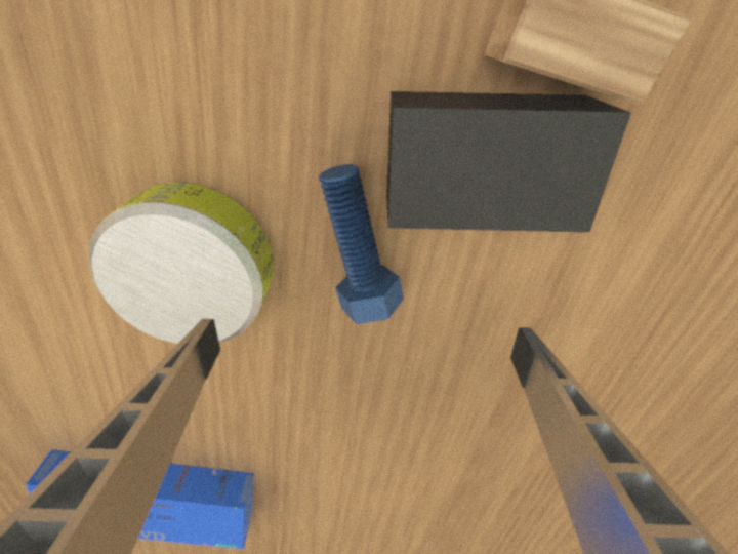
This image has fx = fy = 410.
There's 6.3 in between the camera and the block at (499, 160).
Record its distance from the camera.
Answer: The stated value is 6.3 in.
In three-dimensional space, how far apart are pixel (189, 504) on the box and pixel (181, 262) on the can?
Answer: It comes to 9 in.
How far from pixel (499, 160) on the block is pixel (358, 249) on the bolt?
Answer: It comes to 3 in.
